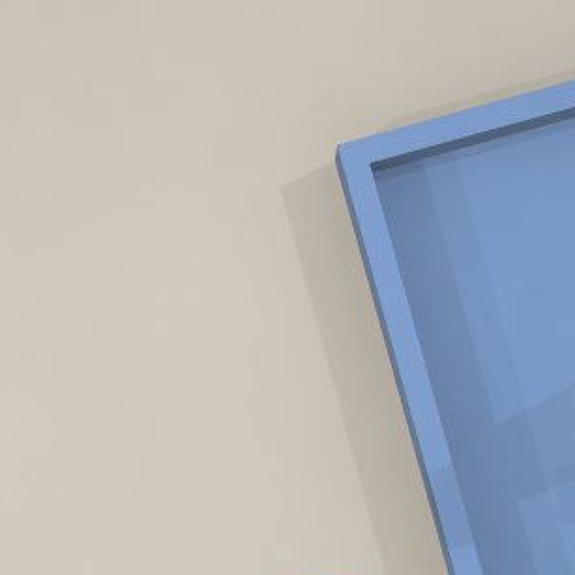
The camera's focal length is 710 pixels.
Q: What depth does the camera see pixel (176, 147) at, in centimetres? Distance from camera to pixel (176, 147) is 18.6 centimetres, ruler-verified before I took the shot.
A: Based on your figure, 18.6 centimetres.
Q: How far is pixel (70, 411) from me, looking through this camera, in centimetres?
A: The depth is 18.4 centimetres.
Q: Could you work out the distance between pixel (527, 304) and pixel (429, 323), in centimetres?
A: Straight line: 2.5 centimetres.
